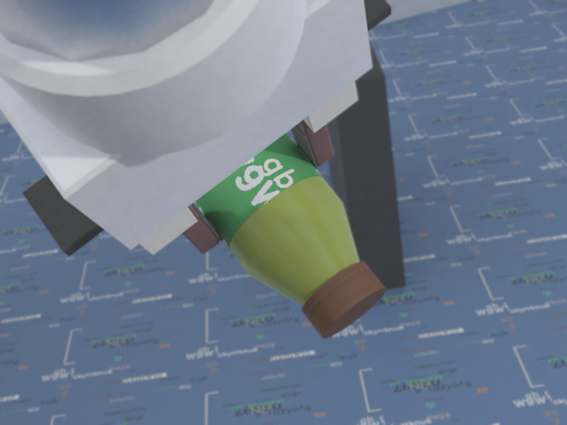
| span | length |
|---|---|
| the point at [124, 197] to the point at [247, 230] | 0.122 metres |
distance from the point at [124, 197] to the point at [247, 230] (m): 0.122
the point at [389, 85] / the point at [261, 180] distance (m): 2.416
